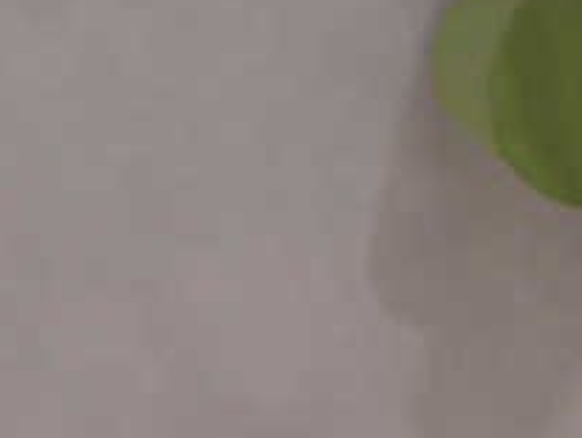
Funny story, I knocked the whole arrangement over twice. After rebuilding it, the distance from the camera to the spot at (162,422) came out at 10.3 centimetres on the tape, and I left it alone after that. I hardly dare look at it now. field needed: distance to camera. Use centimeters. 10.3 centimetres
